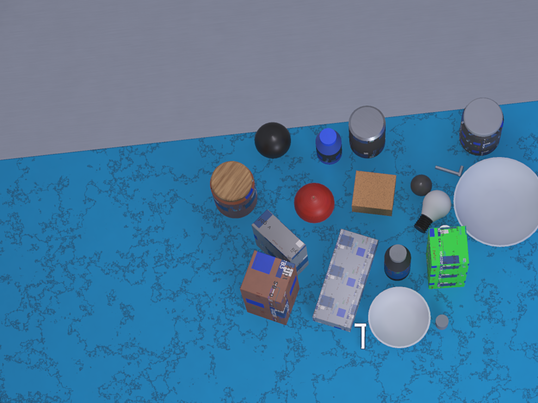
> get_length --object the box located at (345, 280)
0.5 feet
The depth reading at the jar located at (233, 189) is 9.9 feet.
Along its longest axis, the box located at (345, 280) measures 0.5 feet.
